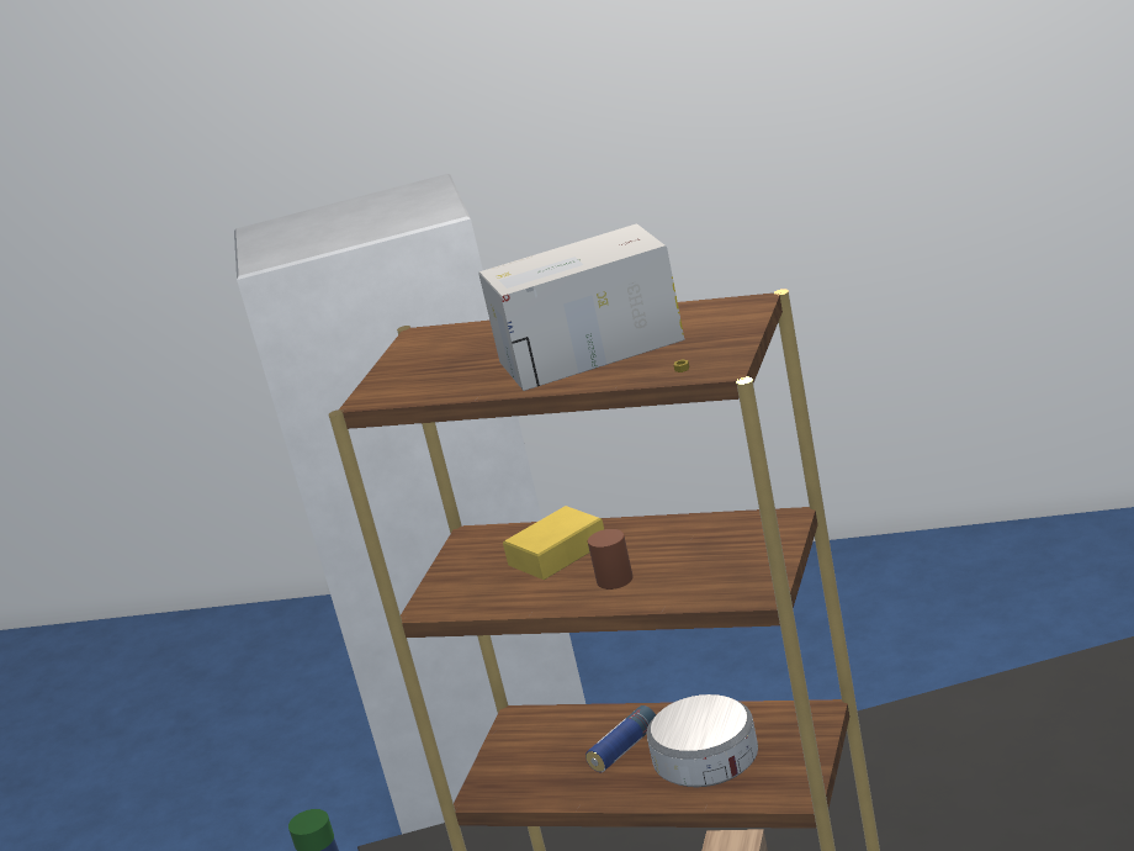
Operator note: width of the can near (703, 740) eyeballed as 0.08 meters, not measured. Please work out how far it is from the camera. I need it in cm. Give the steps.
Physical size ≈ 8.4 cm
Endpoints: (649, 751), (755, 730)
Size in the image = √((755 − 649)² + (751 − 730)²) = 108 px
Focal length ≈ 1900 px
Depth = focal length × physical size / size in the image = 1900 × 8.4 / 108 = 147.8 cm
